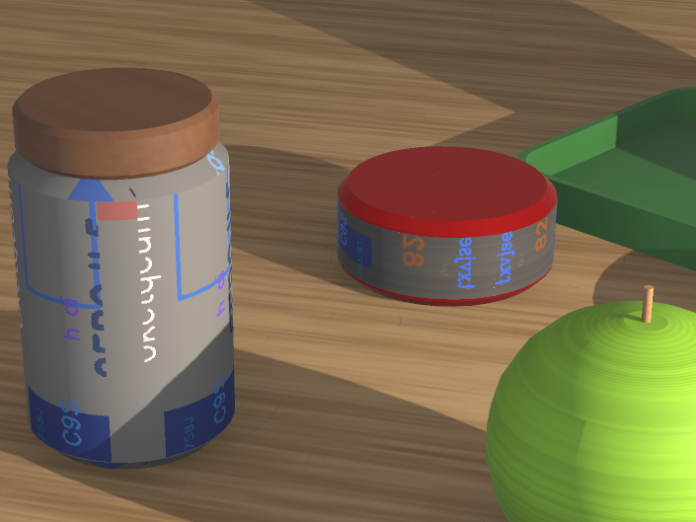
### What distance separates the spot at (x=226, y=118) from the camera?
85.7 cm

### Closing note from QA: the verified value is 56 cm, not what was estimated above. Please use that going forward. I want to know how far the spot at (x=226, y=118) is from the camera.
56 cm

